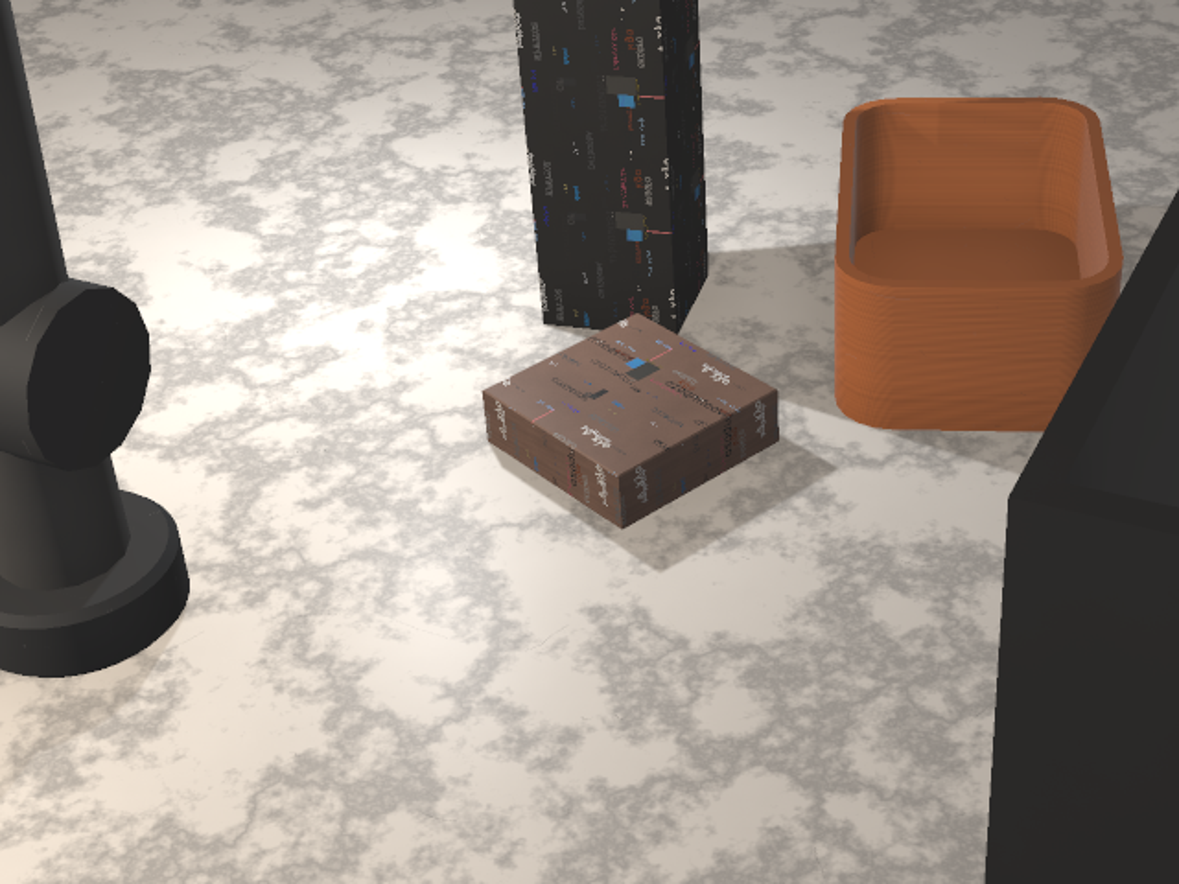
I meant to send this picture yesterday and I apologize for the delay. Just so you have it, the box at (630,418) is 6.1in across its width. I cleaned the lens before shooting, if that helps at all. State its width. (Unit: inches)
6.1
